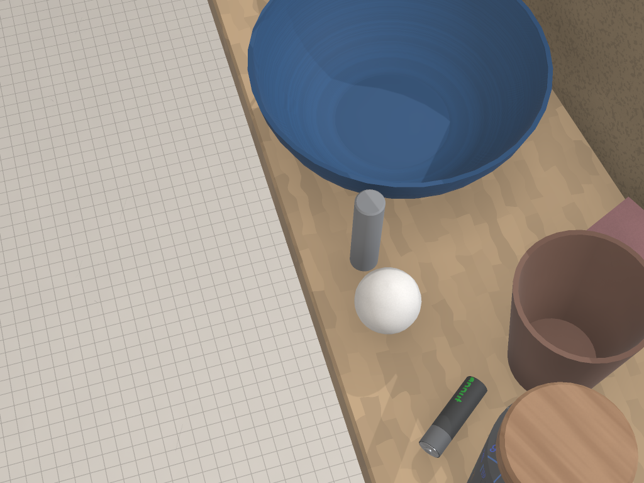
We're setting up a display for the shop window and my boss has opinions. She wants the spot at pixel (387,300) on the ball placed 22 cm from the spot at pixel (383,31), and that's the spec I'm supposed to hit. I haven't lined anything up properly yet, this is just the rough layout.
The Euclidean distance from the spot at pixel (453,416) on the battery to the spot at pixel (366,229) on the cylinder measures 11.7 cm.
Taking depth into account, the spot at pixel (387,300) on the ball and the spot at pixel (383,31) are 21.9 cm apart.
